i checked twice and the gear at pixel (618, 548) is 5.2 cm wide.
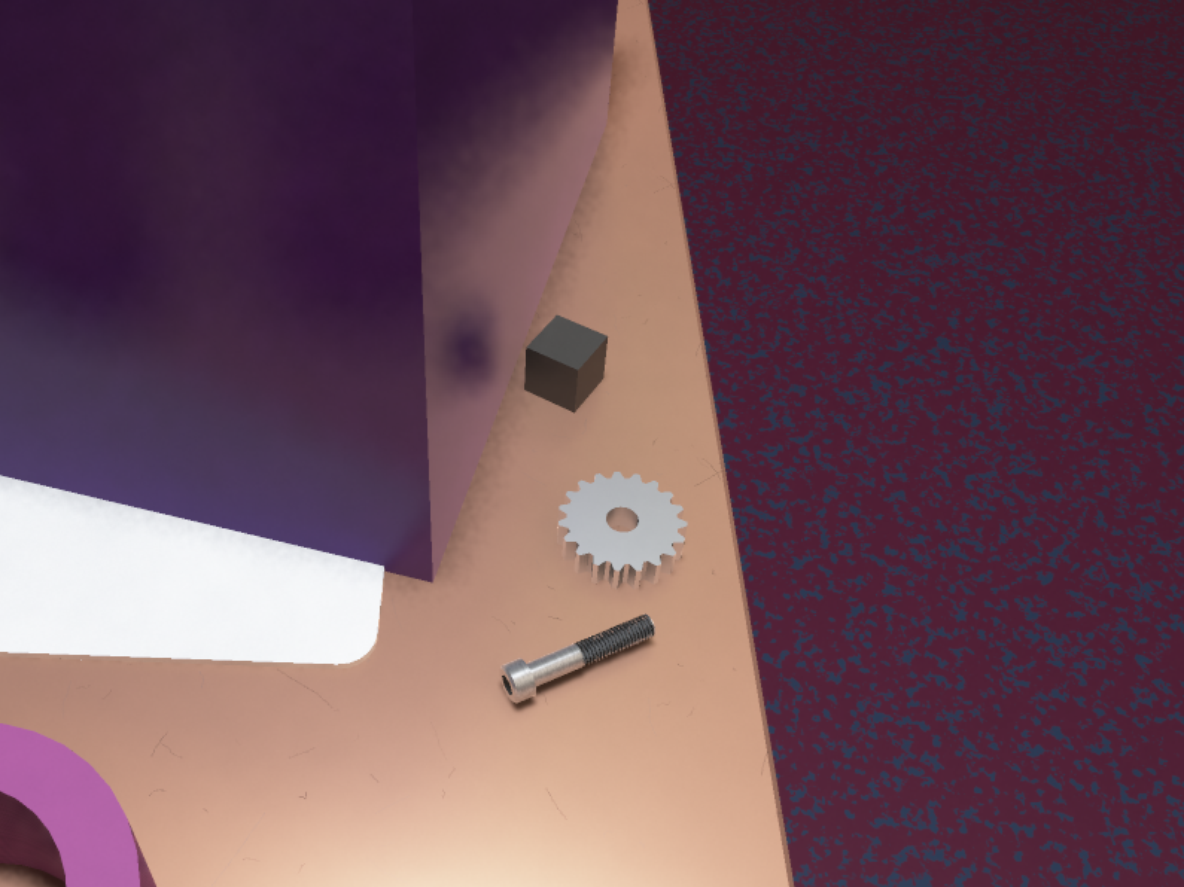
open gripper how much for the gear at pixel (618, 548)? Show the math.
Actual size: about 5.2 cm (as stated)
Answer: 5.2 cm
